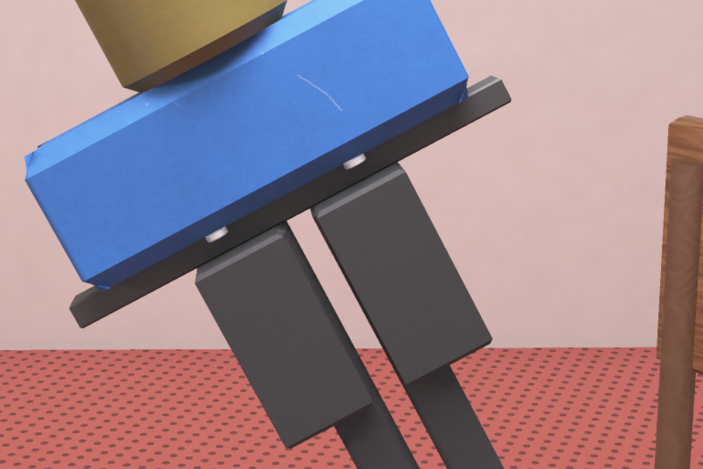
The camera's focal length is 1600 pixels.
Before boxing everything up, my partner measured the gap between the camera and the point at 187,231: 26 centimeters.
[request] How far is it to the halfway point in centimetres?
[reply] 13 centimeters
